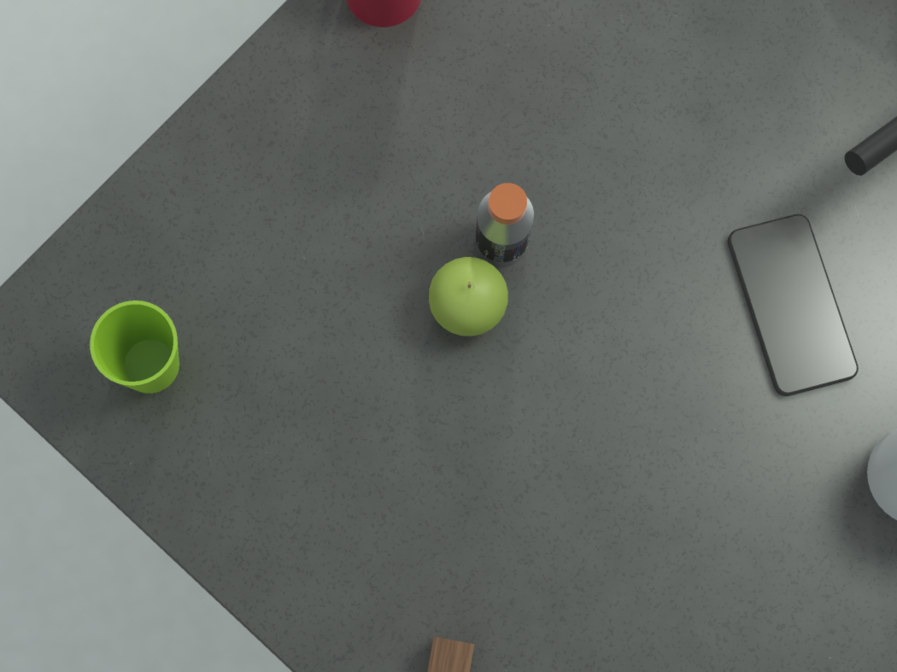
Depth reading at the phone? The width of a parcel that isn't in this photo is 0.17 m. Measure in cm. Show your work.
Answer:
Physical size ~ 7.0 cm
Edge pixels: (752, 317), (832, 292)
Size in pixels = sqrt((832 - 752)**2 + (317 - 292)**2) = 84 px
Focal length ~ 1590 px
Distance = focal length * physical size / size in pixels = 1590 * 7.0 / 84 = 132.5 cm
